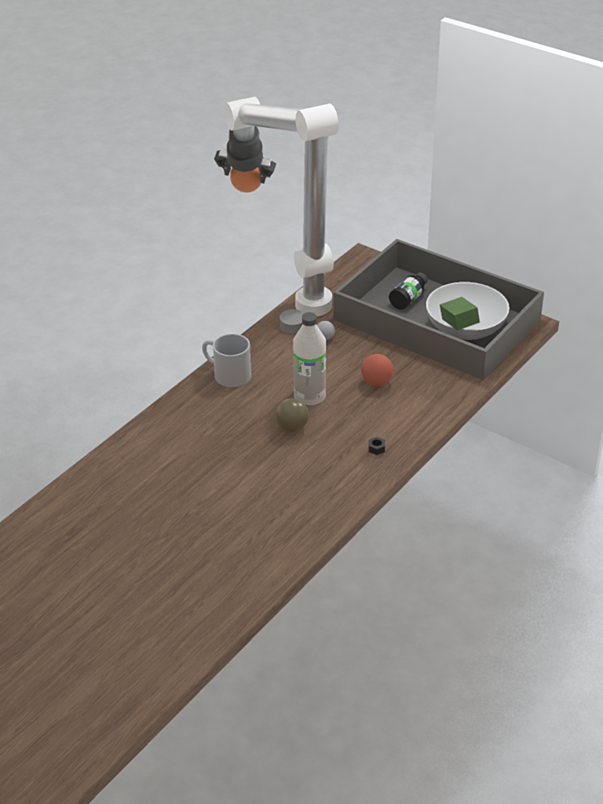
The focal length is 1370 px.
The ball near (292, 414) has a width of 0.06 meters.
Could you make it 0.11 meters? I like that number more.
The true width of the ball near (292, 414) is 0.06 meters.
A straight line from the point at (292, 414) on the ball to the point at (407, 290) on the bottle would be 0.5 meters long.
